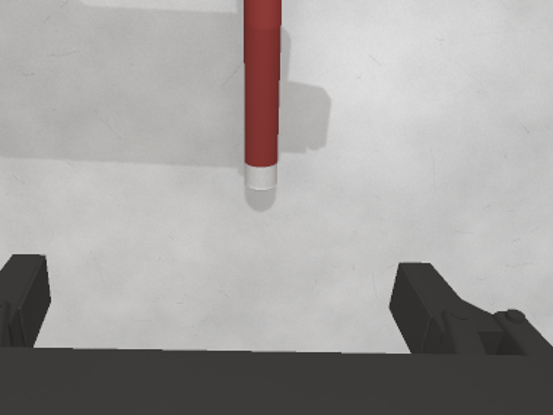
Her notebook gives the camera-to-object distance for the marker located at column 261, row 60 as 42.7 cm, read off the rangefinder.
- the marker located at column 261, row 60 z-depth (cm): 42.7
